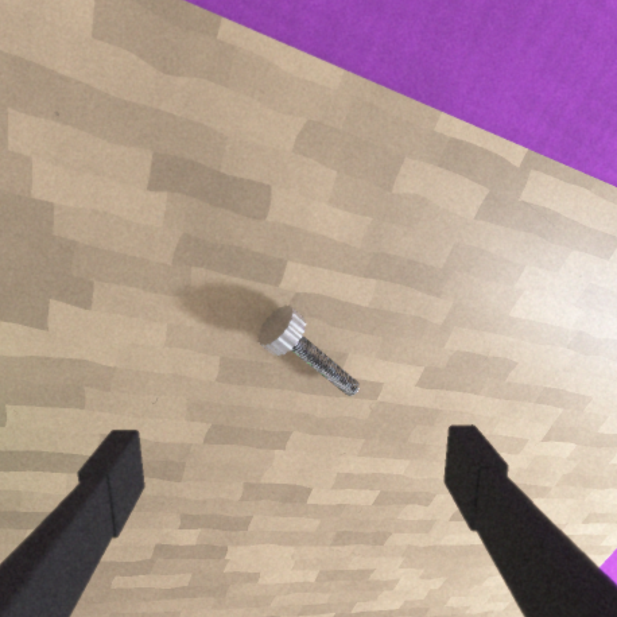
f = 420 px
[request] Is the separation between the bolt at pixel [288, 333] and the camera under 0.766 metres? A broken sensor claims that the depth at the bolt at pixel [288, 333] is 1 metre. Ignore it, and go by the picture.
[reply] yep
